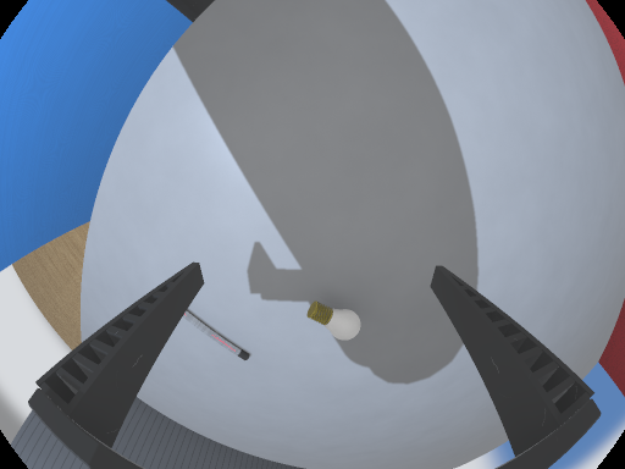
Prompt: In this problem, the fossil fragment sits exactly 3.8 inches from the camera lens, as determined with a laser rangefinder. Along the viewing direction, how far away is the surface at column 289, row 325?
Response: 7 inches

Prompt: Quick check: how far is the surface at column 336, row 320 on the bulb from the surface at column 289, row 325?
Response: 1.8 inches

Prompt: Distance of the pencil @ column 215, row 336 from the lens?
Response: 7.1 inches

